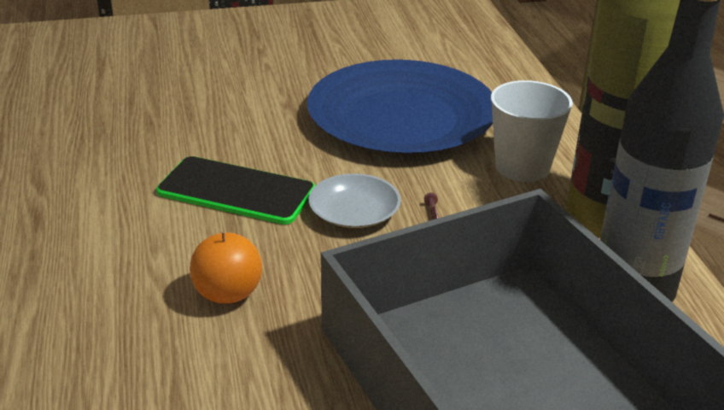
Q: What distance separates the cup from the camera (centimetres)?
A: ~97.8 cm
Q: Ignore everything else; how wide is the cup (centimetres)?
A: ~7.3 cm
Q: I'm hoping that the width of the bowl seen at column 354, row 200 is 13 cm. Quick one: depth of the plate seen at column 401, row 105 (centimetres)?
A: ~114.6 cm
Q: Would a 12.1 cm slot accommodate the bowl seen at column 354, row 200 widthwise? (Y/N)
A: Y
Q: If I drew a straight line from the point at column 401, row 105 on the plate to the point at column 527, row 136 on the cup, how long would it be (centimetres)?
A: ~21.3 cm
